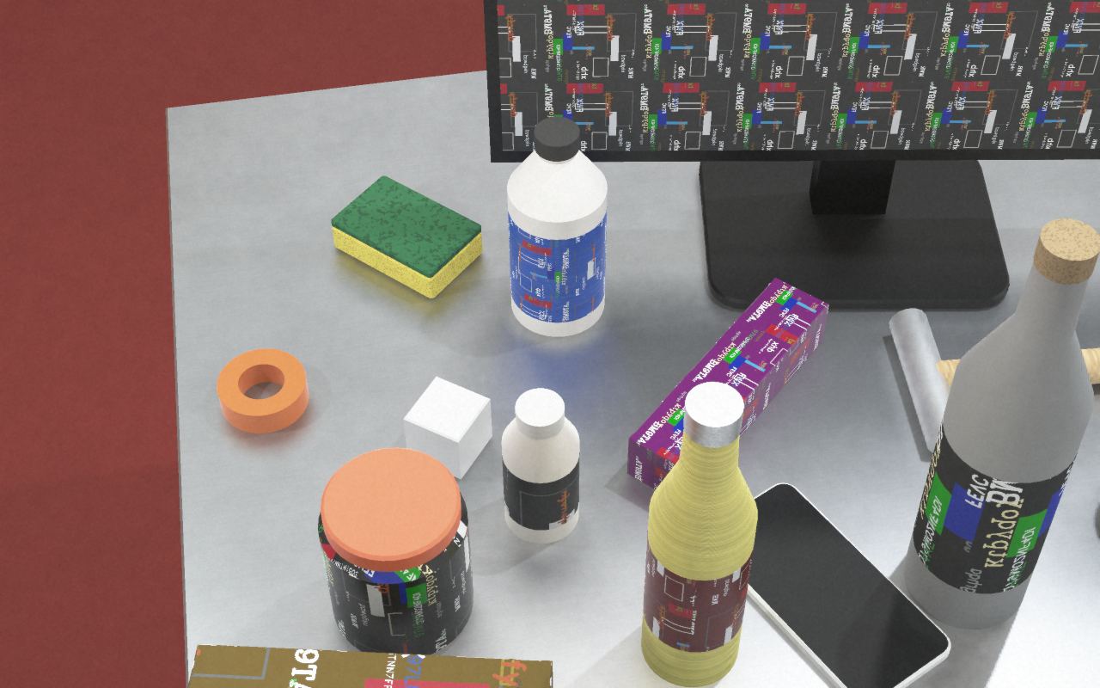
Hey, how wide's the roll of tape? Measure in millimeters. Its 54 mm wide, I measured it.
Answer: 54 mm
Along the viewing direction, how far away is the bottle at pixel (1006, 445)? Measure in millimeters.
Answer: 816 mm
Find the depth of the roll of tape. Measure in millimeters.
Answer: 1024 mm
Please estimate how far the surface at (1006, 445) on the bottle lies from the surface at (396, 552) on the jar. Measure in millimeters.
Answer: 309 mm
